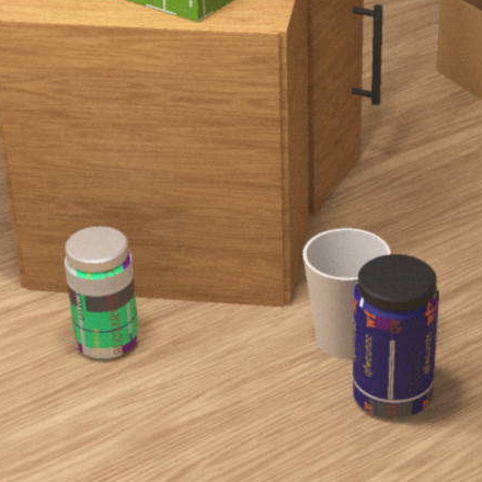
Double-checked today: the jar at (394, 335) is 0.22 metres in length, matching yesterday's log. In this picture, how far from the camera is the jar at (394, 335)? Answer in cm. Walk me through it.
True size = 22.0 cm (your figure)
Edges: (393, 418), (397, 254)
Size in the image = sqrt((397 - 393)^2 + (418 - 254)^2) = 164 px
Focal length: about 1440 px
Distance from the camera = focal length * true size / size in the image = 1440 * 22.0 / 164 = 193.2 cm
